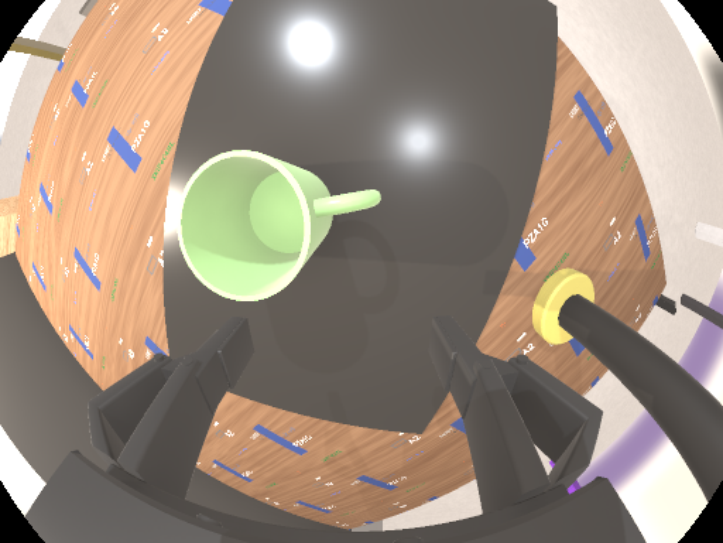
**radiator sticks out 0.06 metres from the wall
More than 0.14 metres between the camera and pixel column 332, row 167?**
Yep.

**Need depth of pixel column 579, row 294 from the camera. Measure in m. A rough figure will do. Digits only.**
0.22

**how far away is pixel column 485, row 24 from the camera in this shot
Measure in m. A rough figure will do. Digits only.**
0.15

